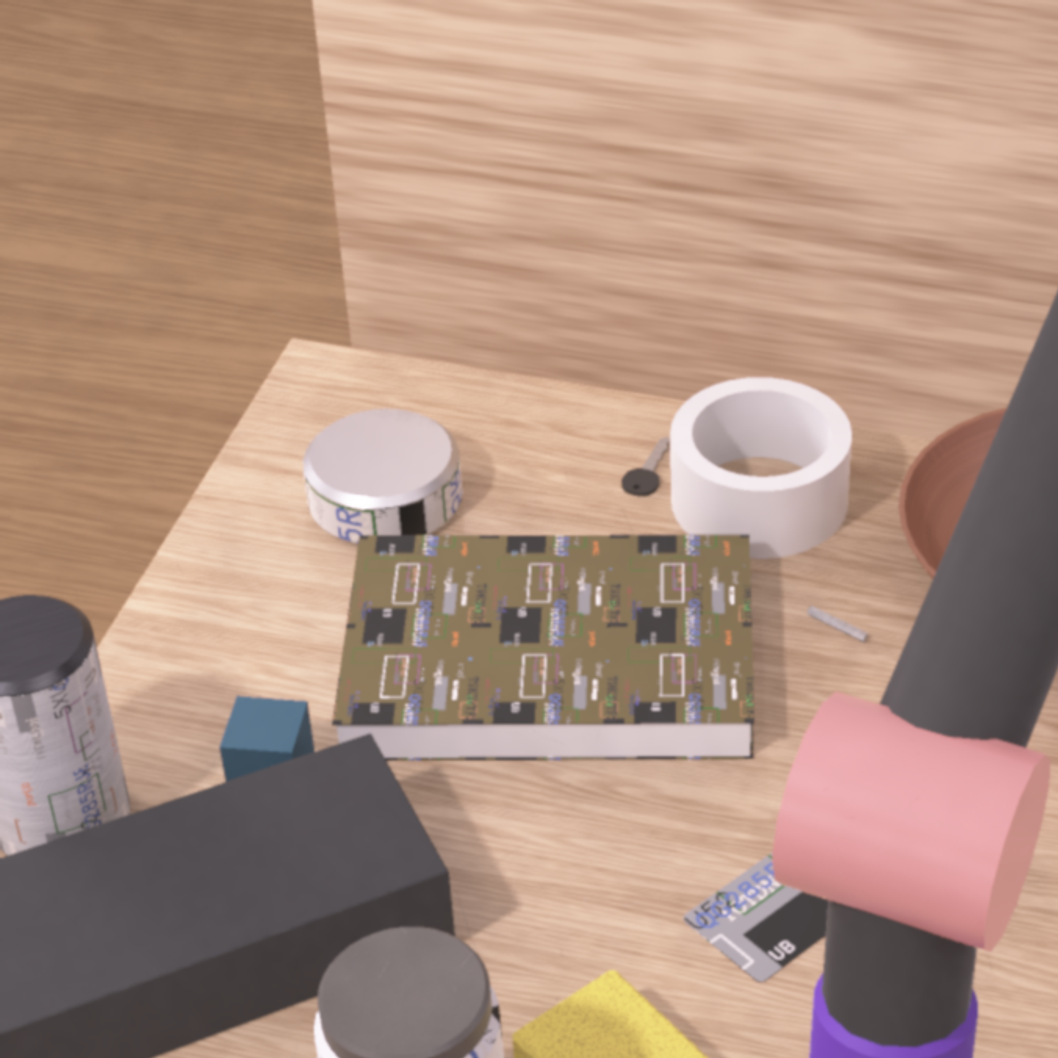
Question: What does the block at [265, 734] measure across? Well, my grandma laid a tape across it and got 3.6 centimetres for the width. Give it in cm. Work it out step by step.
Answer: Actual span = 3.6 cm (your figure)
So the width is 3.6 cm.
